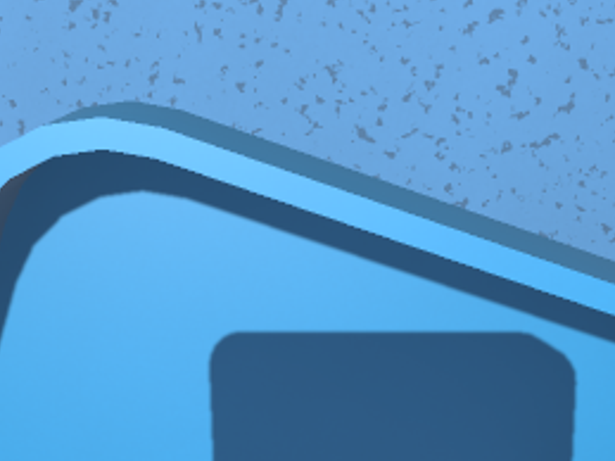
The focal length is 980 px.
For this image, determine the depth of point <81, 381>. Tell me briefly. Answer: 151 millimeters from the camera.
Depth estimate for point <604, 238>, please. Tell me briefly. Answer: 154 millimeters, roughly.
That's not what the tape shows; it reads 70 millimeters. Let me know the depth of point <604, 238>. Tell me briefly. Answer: The camera is 70 millimeters from point <604, 238>.
